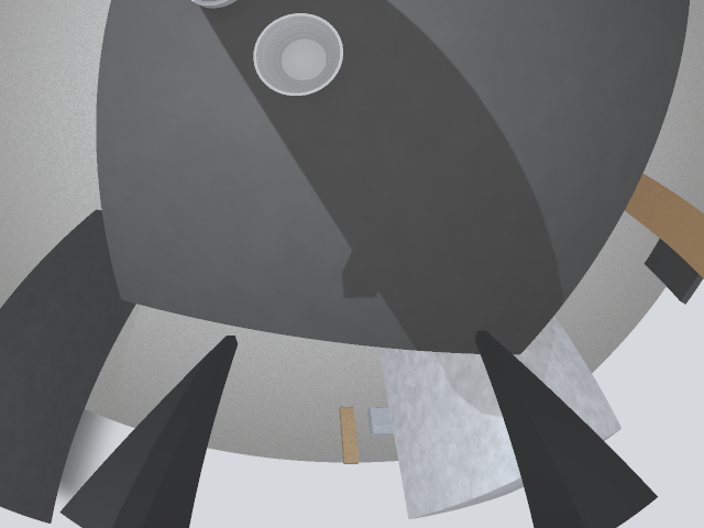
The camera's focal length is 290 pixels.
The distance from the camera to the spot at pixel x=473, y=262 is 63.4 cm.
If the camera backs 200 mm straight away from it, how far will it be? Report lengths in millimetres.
834 mm.
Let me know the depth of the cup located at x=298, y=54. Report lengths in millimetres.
Approximately 361 mm.
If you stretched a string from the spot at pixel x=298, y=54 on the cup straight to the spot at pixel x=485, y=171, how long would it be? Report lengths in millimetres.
Approximately 394 mm.
